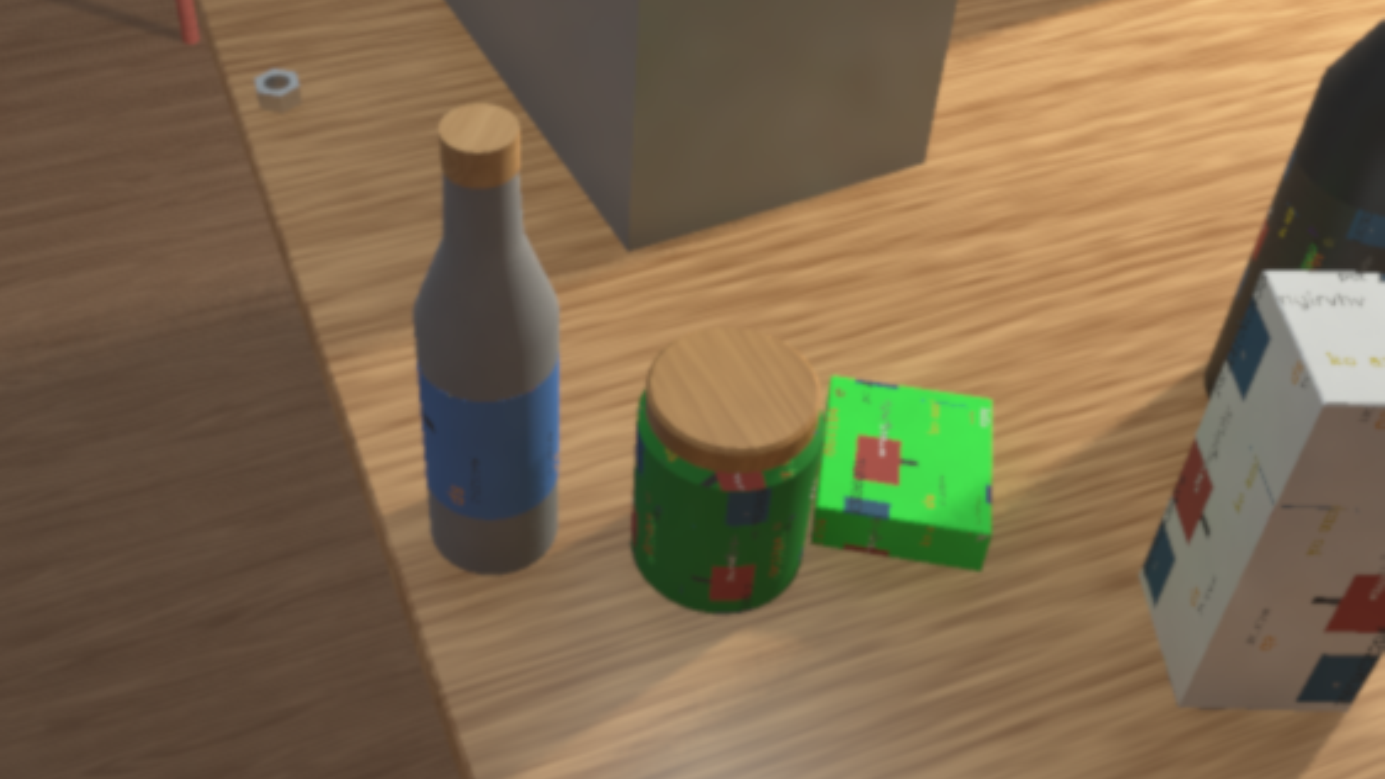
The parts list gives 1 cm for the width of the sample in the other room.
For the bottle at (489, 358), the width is 6 cm.
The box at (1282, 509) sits 58 cm from the camera.
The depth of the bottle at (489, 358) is 62 cm.
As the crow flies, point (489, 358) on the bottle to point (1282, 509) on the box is 30 cm.
